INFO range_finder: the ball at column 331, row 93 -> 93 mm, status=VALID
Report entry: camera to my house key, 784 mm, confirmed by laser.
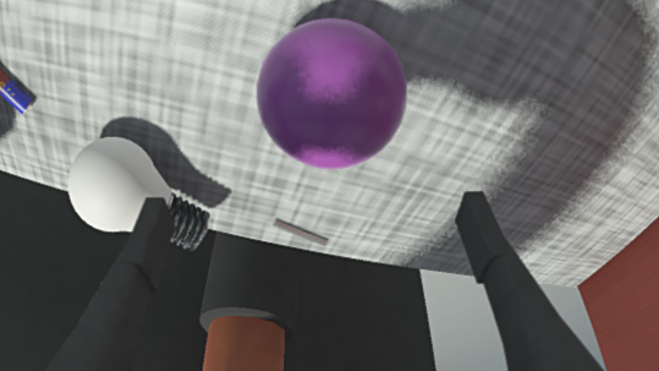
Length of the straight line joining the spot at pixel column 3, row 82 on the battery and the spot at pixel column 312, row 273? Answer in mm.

437 mm.

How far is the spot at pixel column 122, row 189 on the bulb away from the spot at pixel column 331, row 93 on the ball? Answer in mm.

95 mm.

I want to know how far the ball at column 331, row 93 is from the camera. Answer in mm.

93 mm.

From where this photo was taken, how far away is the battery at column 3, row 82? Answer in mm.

121 mm.

